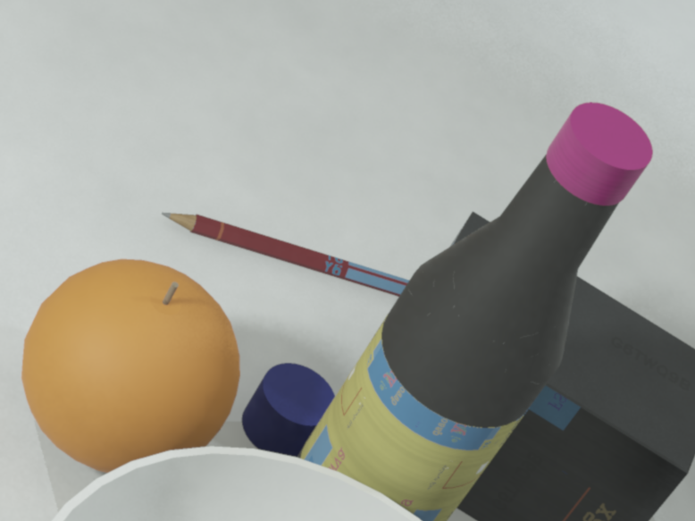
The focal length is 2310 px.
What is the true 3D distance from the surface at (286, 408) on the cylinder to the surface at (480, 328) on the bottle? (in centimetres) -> 14.6
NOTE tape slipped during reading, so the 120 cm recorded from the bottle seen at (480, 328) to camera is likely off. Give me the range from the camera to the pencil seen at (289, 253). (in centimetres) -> 98.6
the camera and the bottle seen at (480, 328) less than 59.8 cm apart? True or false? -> False.
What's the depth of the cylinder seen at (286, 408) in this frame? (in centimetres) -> 90
